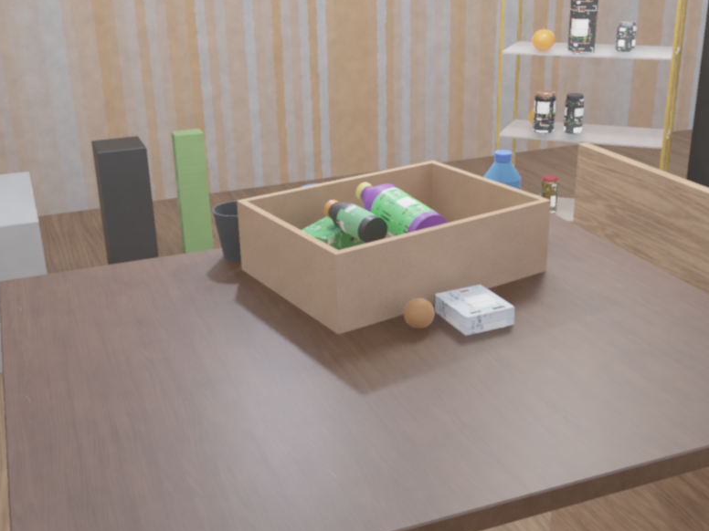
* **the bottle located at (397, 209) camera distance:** 53 in
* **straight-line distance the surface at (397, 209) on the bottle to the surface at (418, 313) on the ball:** 7.4 in
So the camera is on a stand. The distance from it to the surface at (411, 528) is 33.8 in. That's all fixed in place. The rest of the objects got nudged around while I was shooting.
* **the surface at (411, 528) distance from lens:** 33.8 in
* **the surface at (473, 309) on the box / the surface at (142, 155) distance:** 91 in
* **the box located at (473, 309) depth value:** 49.2 in
